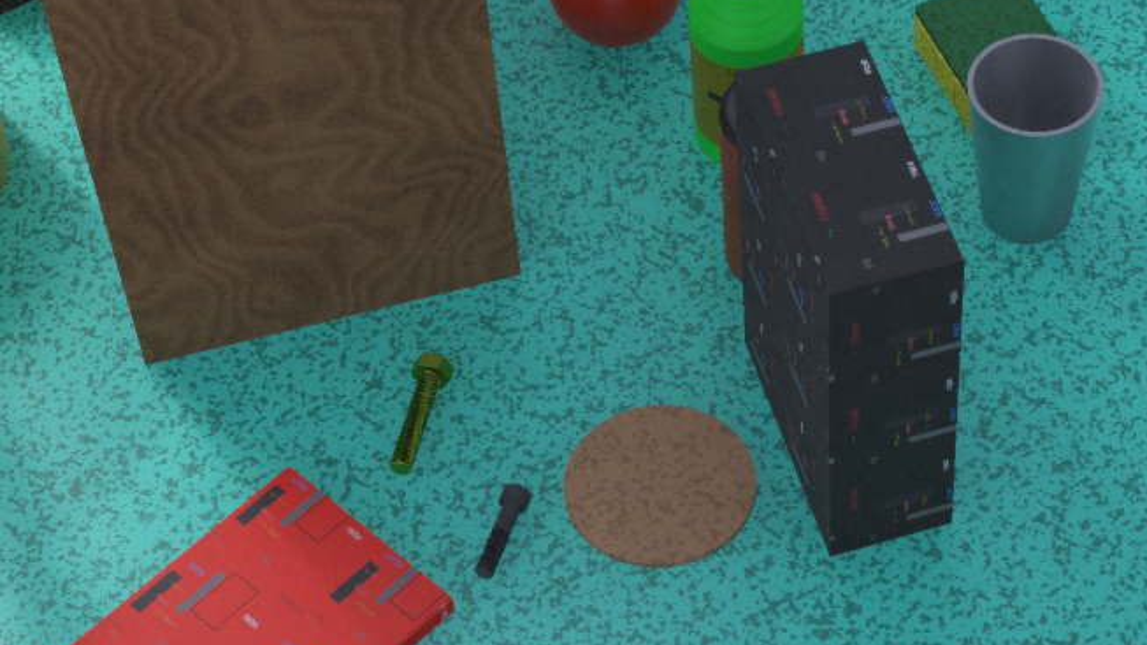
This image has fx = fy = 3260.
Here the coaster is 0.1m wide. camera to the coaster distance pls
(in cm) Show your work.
True span = 10.0 cm, as given
Edge pixels: (564, 485), (756, 485)
Apparent span = 756 − 564 = 192 px
Distance from the camera = focal length × true span / apparent span = 3260 × 10.0 / 192 = 169.8 cm
